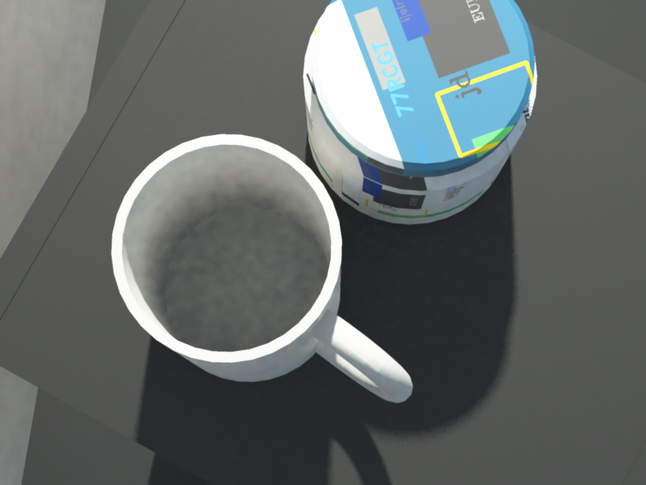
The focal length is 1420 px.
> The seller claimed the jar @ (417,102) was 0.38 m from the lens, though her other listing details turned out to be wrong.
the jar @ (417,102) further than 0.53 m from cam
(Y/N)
N
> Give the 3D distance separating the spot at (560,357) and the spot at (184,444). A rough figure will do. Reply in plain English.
About 0.14 m, straight-line.
